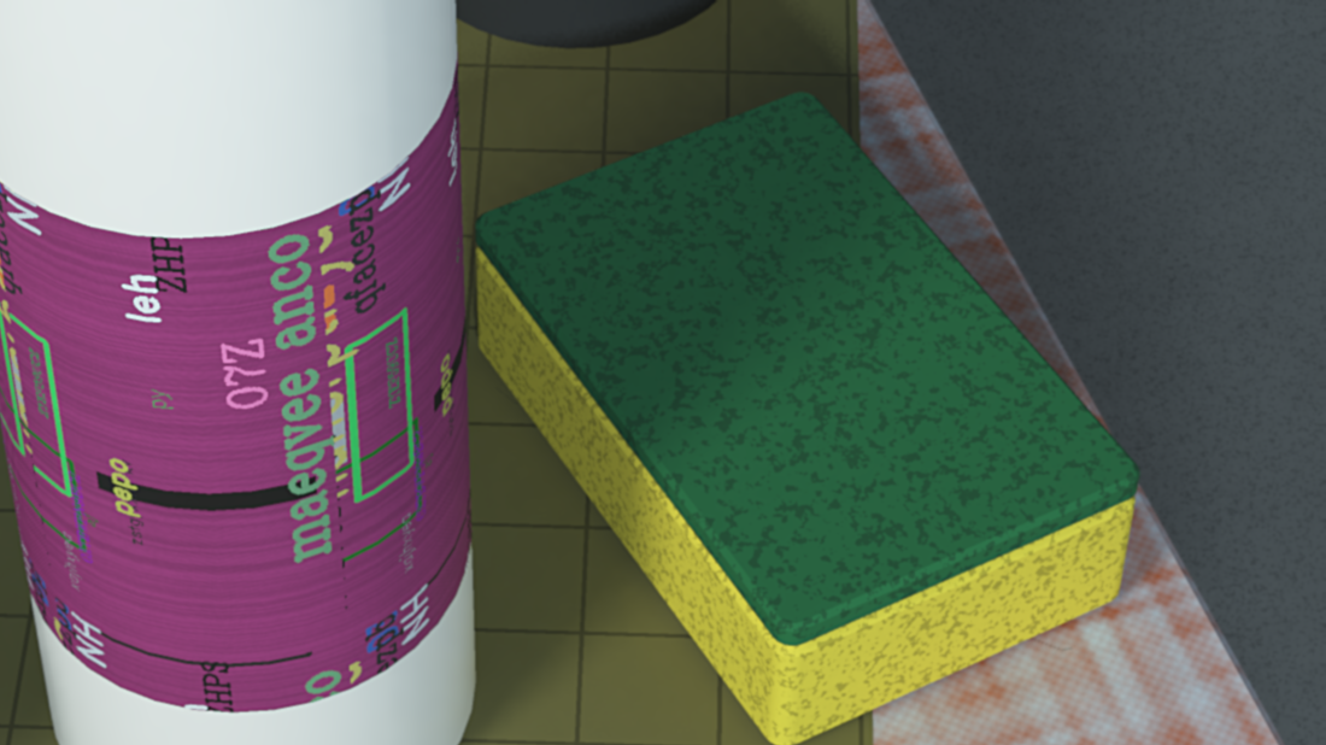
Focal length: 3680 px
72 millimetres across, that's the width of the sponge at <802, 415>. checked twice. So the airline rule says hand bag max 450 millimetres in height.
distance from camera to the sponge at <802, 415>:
585 millimetres
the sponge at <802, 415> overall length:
106 millimetres
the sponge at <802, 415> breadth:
72 millimetres
